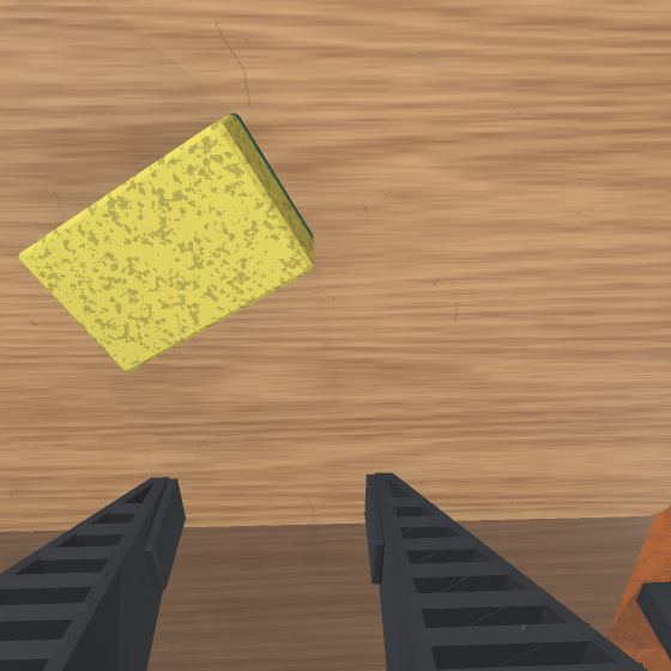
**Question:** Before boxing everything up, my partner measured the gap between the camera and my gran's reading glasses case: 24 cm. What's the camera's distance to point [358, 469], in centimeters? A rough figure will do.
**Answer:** 29 cm.

